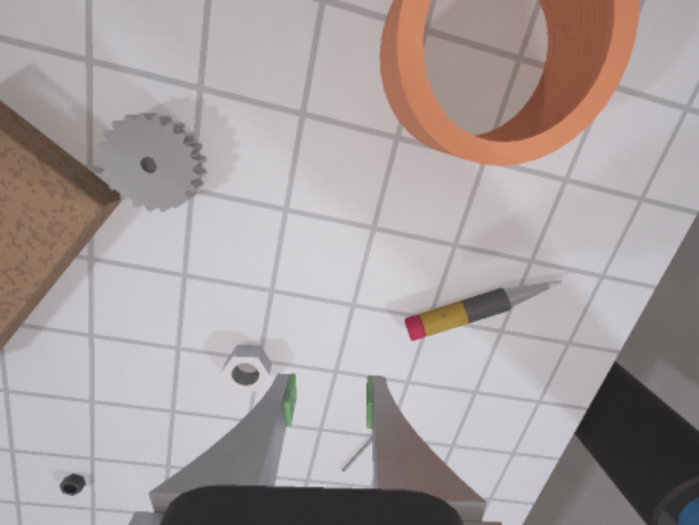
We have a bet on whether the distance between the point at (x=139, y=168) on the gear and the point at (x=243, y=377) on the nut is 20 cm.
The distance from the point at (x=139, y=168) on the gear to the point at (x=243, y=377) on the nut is 14 cm.
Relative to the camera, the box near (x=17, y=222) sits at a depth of 19 cm.
